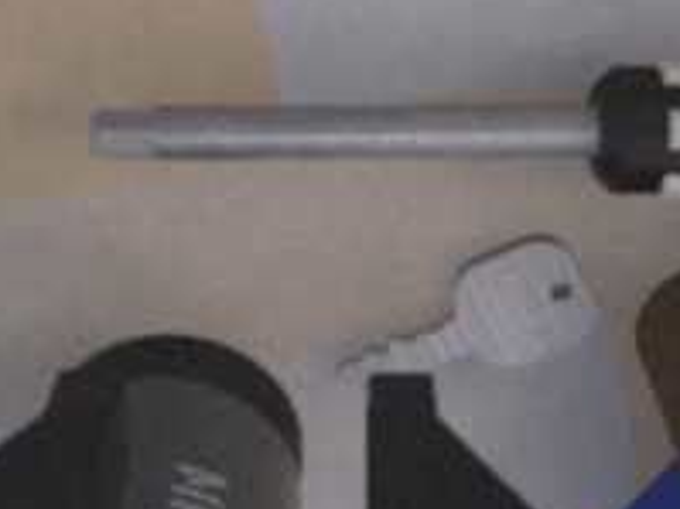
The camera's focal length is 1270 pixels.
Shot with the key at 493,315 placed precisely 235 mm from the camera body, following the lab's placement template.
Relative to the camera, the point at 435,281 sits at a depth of 236 mm.
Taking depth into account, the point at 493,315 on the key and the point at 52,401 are 116 mm apart.
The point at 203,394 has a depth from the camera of 226 mm.
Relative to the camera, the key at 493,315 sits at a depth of 235 mm.
